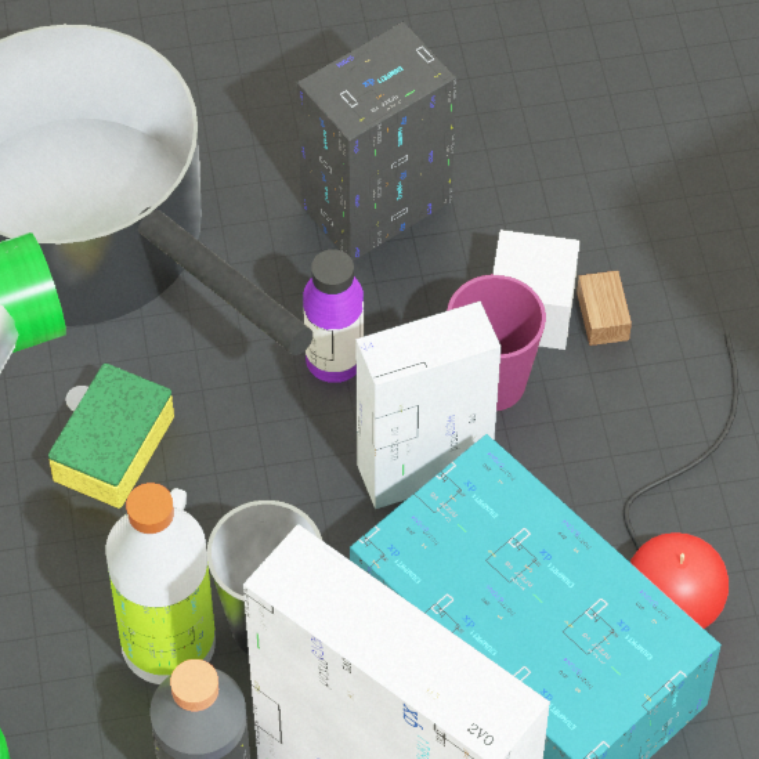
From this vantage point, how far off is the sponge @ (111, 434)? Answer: roughly 2.01m
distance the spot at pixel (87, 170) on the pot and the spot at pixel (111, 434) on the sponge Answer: roughly 0.26m
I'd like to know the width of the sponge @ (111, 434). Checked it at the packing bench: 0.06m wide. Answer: 0.06m
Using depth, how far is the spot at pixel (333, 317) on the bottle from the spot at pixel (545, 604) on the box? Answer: roughly 0.26m
